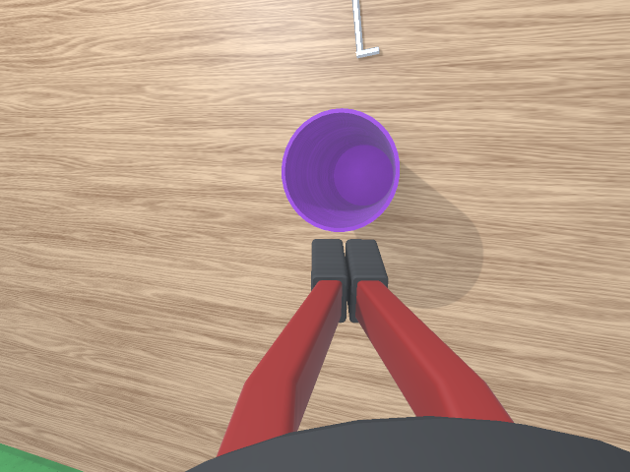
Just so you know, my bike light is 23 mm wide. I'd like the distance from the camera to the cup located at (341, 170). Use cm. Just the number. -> 39.4
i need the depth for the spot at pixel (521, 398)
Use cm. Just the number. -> 36.8
